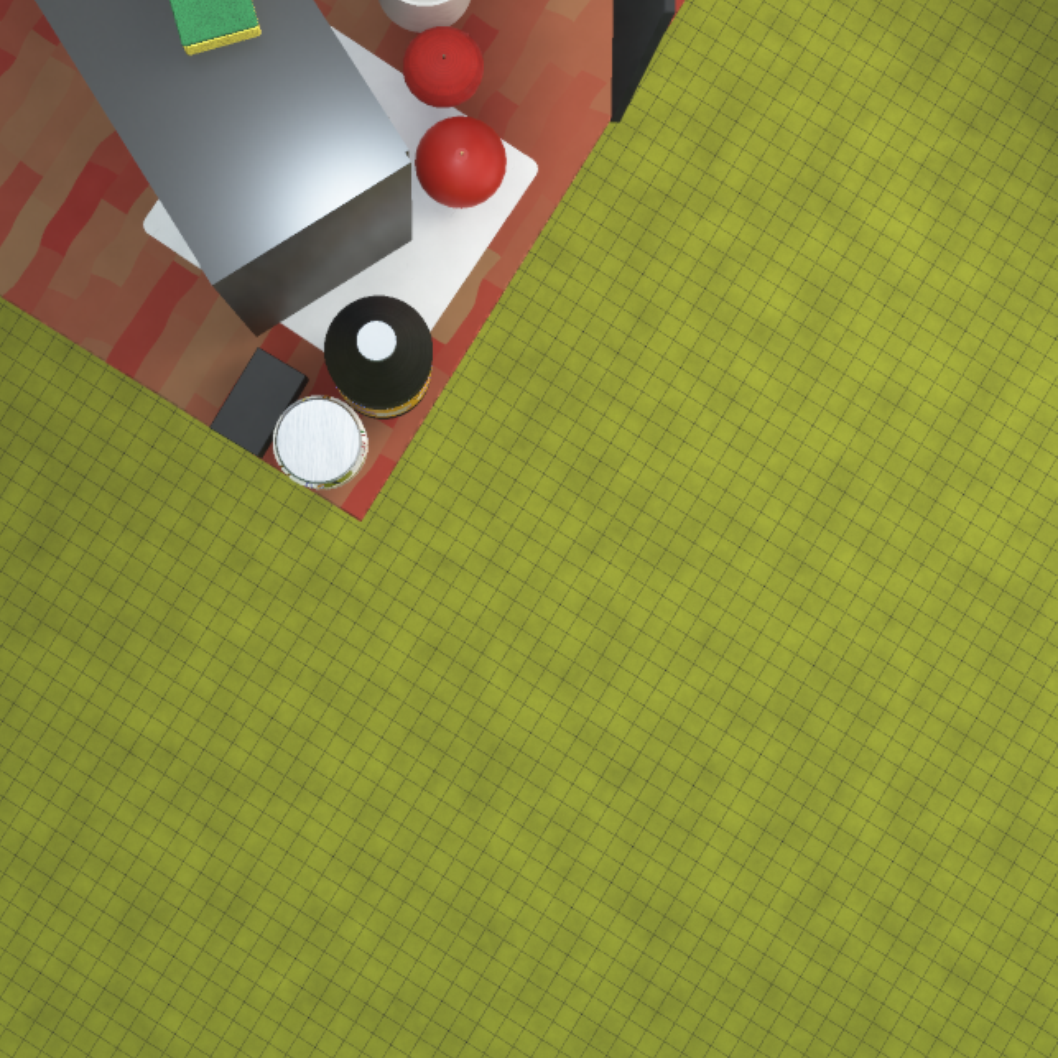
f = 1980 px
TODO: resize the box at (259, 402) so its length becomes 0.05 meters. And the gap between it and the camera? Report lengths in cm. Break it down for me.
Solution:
True size ≈ 8.3 cm
Endpoints: (235, 442), (284, 362)
Apparent size = √((284 − 235)² + (442 − 362)²) = 94 px
Depth = focal length × true size / apparent size = 1980 × 8.3 / 94 = 174.8 cm
